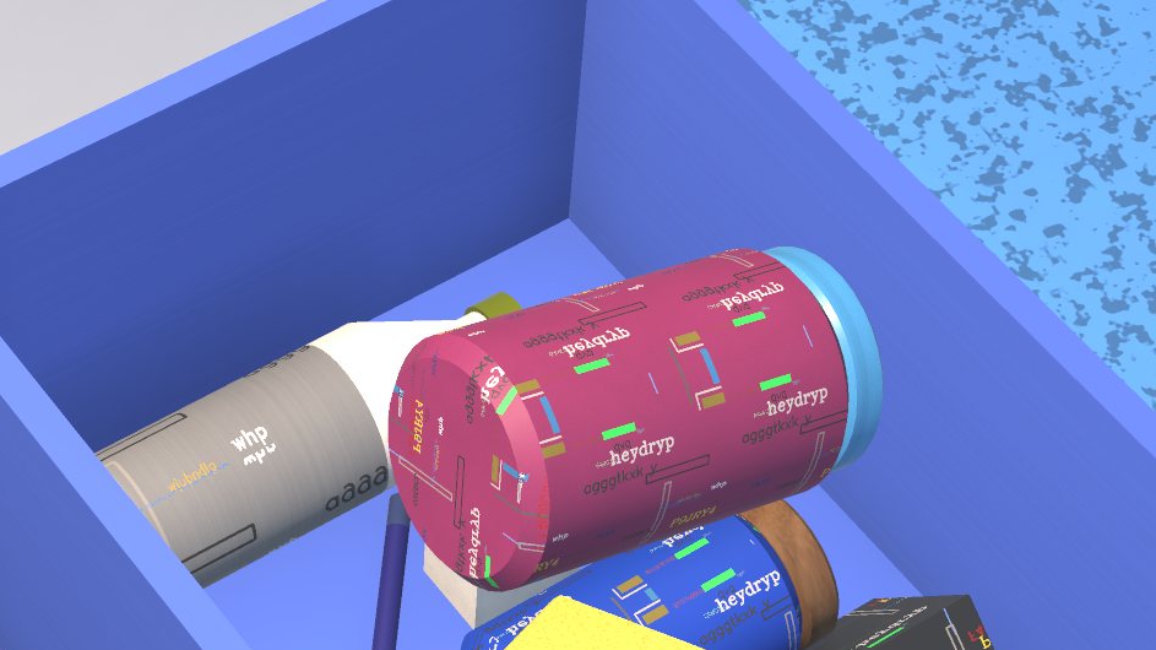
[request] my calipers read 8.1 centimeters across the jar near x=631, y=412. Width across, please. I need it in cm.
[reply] 8.1
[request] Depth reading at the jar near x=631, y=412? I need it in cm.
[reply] 112.6
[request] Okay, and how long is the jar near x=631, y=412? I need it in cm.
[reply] 16
